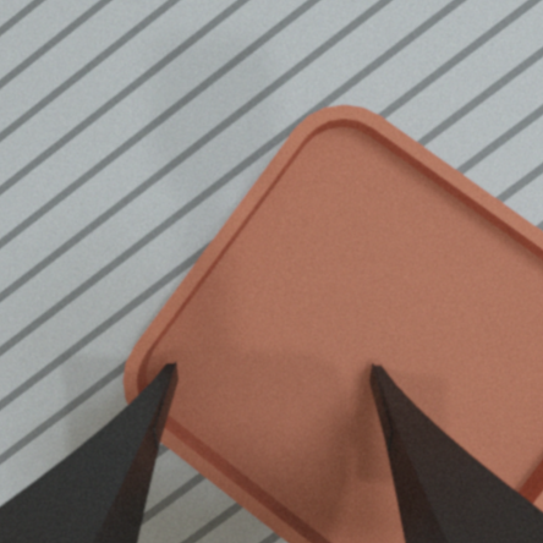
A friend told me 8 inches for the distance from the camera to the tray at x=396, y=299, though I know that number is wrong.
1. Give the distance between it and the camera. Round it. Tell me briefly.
It's roughly 6 inches from the lens.
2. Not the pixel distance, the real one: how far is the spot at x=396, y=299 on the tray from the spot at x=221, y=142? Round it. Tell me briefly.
Straight line: 3 inches.
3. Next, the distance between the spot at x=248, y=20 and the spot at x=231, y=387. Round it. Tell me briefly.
Straight line: 5 inches.
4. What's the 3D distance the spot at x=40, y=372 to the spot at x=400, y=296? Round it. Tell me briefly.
It comes to 5 inches.
